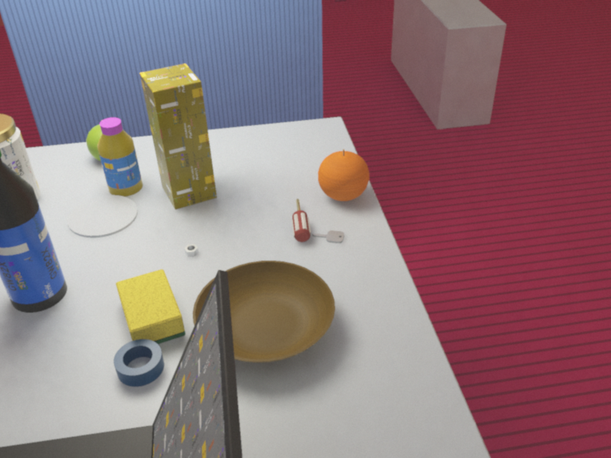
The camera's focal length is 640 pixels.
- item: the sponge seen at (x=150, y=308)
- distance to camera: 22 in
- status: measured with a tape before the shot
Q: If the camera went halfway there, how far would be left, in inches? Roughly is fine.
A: Going by the figure you gave, it's 11 in.
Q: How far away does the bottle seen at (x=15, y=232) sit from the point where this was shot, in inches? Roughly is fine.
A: 21 in.
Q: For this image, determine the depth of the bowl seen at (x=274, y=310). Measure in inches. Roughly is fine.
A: 23 in from the camera.
